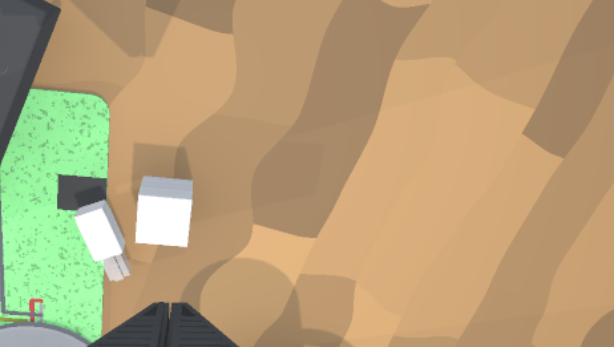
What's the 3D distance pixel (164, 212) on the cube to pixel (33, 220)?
It comes to 8 cm.
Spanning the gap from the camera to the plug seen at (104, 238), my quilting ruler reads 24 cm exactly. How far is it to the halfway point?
That would be 12 cm.
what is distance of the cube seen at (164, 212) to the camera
The depth is 23 cm.
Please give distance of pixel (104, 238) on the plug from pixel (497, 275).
Straight line: 22 cm.
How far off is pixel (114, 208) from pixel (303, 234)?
10 cm
